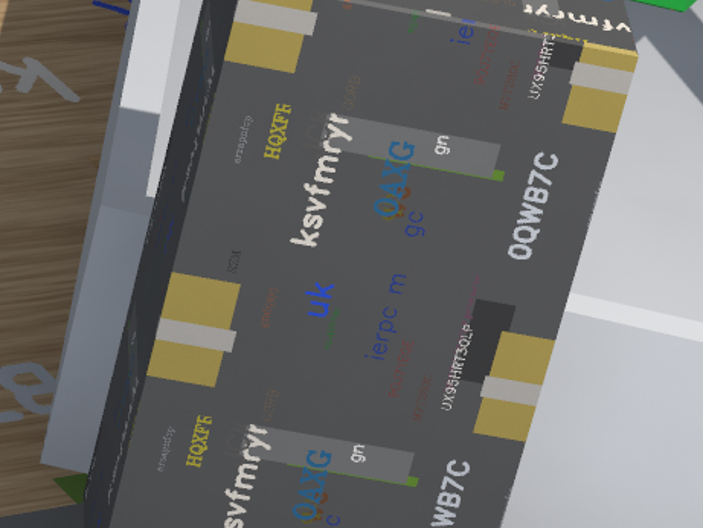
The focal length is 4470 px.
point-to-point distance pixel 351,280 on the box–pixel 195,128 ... 50 mm.
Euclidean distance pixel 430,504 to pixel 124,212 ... 109 mm.
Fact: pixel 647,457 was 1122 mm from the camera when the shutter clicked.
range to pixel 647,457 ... 1122 mm.
